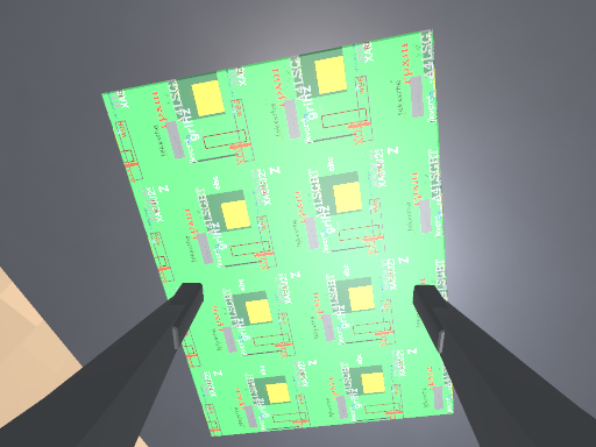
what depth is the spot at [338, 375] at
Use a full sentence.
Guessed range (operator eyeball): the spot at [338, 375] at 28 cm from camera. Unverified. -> The distance between the lens and the spot at [338, 375] is 20.6 cm.
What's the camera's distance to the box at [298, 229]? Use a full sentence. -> The camera sees the box at [298, 229] at a depth of 17.9 cm.
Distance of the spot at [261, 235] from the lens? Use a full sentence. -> Measured from the camera, the spot at [261, 235] is 18.1 cm away.
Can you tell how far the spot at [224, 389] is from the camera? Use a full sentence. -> The spot at [224, 389] sits 21.3 cm from the camera.
